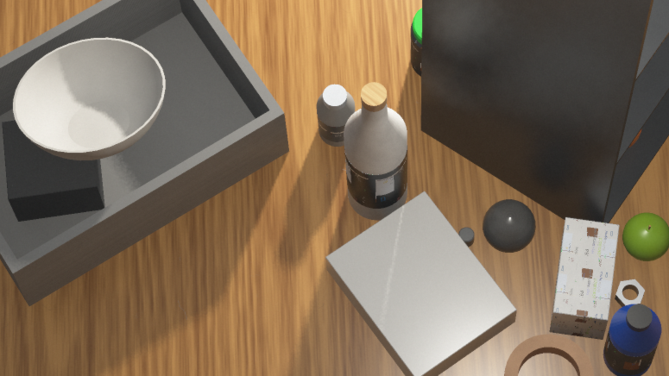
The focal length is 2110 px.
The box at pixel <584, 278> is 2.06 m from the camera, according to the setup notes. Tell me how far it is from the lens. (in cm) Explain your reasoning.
Depth = 206.0 cm (your figure)
So the depth is 206.0 cm.
